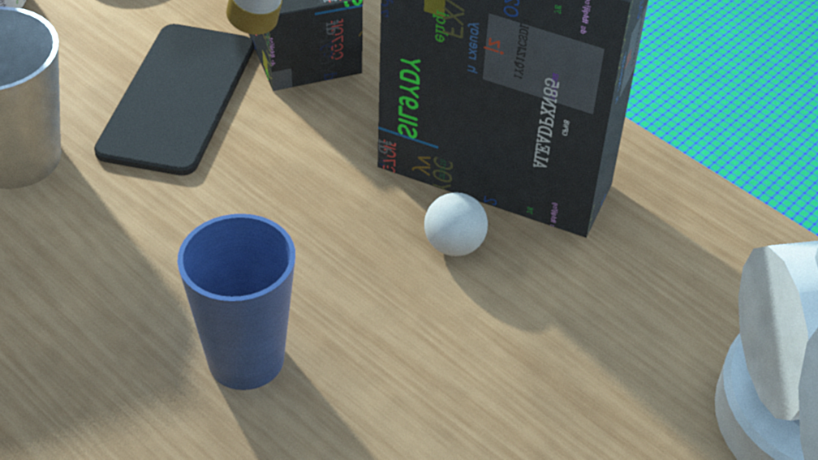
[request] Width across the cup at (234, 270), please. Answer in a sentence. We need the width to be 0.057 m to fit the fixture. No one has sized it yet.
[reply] For the cup at (234, 270), the width is 0.058 m.
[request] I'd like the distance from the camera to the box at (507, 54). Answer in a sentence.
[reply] The distance from the camera to the box at (507, 54) is 0.838 m.
